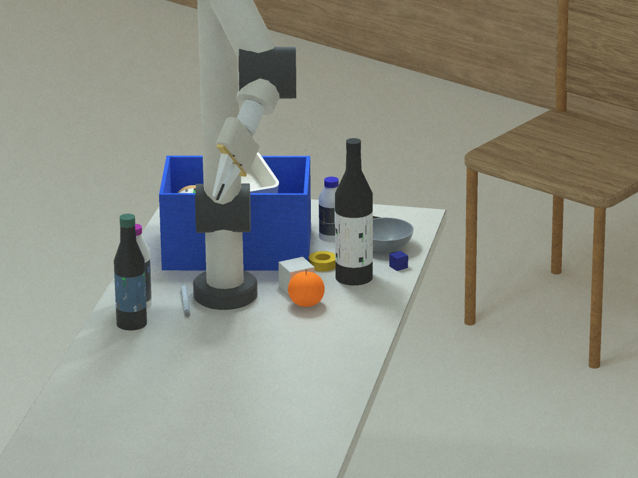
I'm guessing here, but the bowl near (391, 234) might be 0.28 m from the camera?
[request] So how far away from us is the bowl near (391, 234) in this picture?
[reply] approx. 5.75 m
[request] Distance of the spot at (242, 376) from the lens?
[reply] approx. 5.21 m
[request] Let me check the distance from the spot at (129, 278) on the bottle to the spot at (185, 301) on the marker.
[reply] approx. 0.18 m
